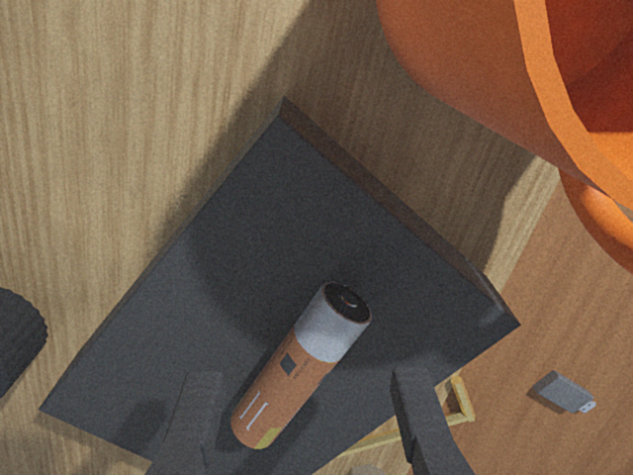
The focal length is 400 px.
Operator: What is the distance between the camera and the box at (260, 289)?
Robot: 0.132 m
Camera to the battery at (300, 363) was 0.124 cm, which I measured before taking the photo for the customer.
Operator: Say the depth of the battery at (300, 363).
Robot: That 0.124 cm doesn't fit this picture. I'd estimate 0.124 m.
